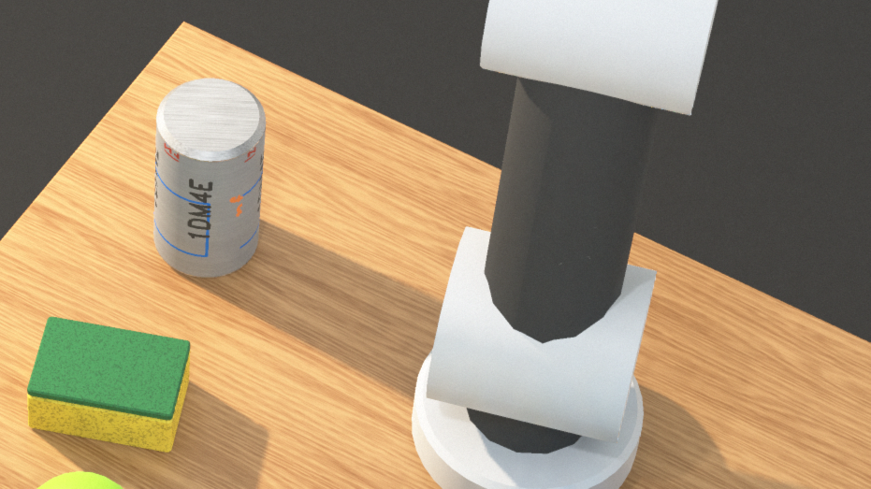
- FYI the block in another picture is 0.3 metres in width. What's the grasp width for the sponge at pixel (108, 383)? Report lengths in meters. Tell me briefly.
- The physical width of the sponge at pixel (108, 383) comes out to 0.1 metres.
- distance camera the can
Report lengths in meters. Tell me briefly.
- Measured from the camera, the can is 1.9 metres away.
